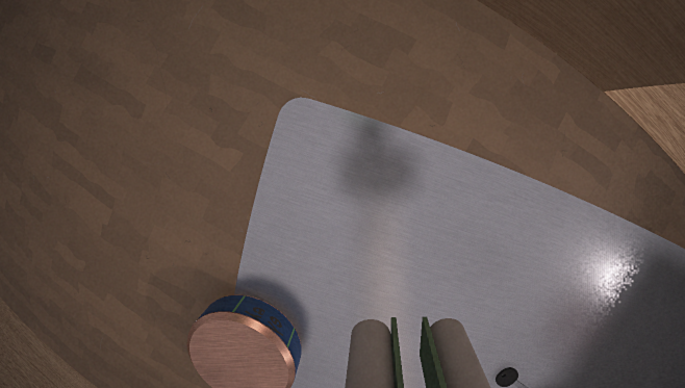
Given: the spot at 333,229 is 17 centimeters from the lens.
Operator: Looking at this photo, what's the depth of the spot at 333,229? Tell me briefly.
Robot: The answer is 17 centimeters.
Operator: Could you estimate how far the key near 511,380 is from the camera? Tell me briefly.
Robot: 18 centimeters from the camera.
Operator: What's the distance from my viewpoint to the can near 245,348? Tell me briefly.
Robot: That's 16 centimeters.
